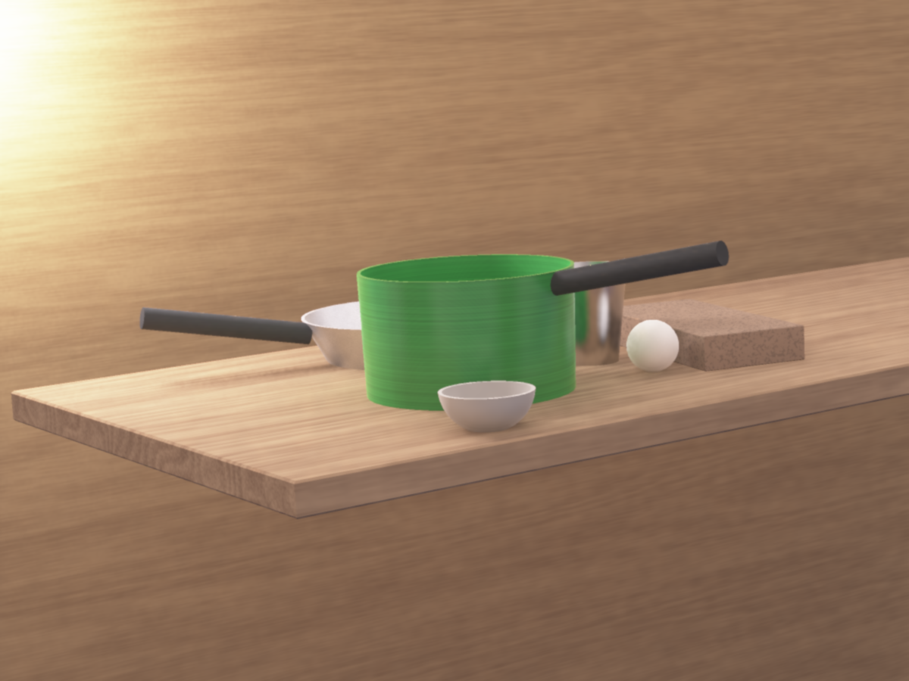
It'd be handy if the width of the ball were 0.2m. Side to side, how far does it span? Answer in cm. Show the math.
Depth ~ 189.3 cm
Edge pixels: (626, 346), (678, 346)
Span in the image = 678 - 626 = 52 px
Focal length ~ 2010 px
True span = depth * span in the image / focal length = 189.3 * 52 / 2010 = 4.9 cm
